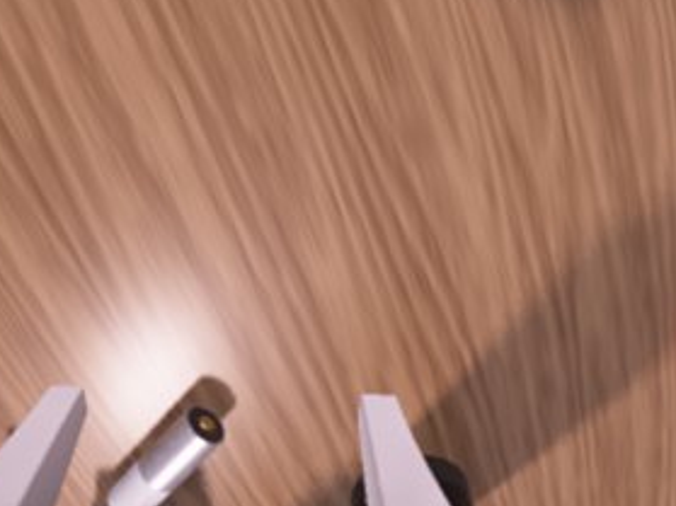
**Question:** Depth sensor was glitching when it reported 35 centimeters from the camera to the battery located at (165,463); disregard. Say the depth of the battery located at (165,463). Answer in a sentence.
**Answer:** It's roughly 29.5 centimeters from the lens.

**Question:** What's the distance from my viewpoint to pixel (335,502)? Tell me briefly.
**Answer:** Depth: 33.8 centimeters.

